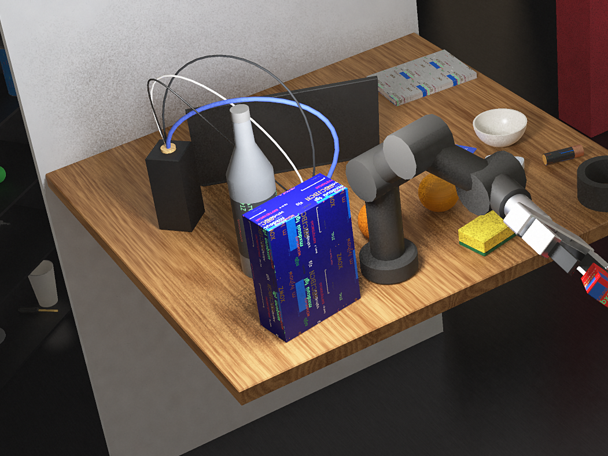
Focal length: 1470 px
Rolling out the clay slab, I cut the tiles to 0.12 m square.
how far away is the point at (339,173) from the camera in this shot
2.7 m

